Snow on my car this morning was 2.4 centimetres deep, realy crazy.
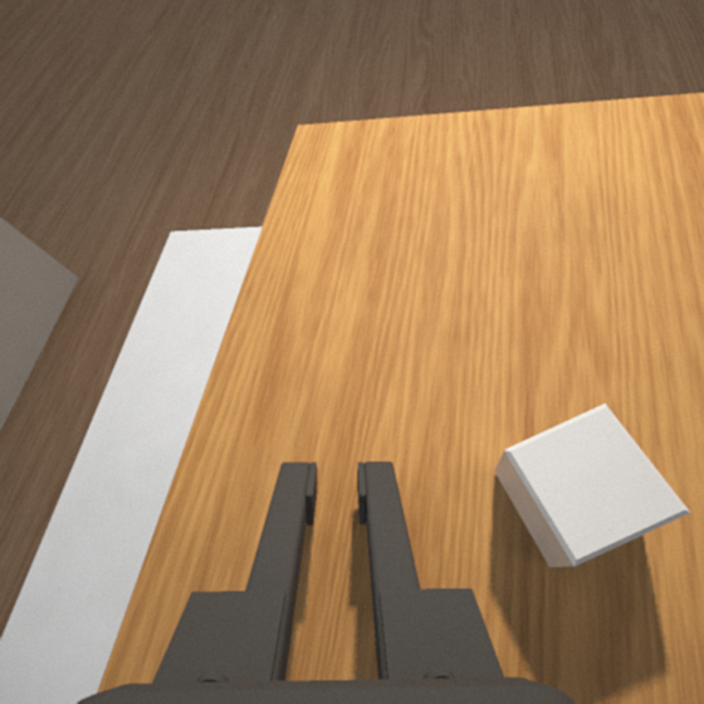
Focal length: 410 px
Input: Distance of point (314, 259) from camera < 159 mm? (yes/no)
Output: no
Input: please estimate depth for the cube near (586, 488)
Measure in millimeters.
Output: 114
